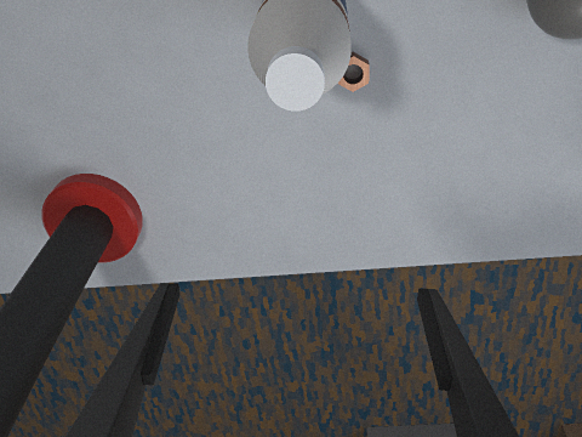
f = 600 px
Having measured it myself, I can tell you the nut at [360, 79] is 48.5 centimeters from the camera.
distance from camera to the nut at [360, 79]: 48.5 centimeters.
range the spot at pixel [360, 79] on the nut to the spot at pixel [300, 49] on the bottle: 19.5 centimeters.
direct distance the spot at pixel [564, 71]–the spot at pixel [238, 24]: 26.9 centimeters.
